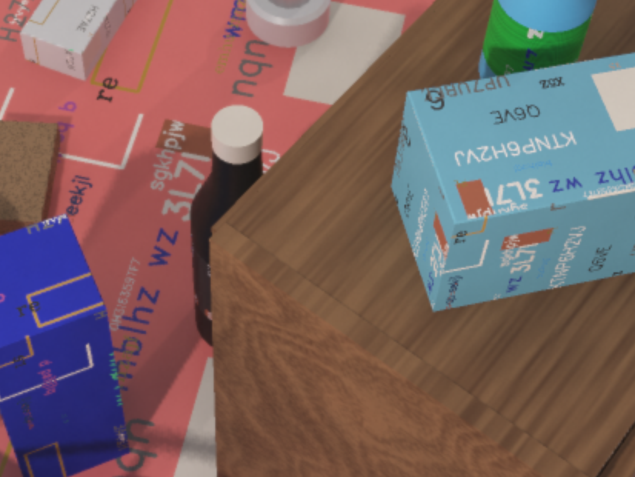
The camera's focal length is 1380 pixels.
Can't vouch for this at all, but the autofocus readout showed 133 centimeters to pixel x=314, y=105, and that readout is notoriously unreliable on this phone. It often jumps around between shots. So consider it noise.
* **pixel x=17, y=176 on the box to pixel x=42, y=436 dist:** 24 centimeters.
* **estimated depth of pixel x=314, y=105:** 110 centimeters.
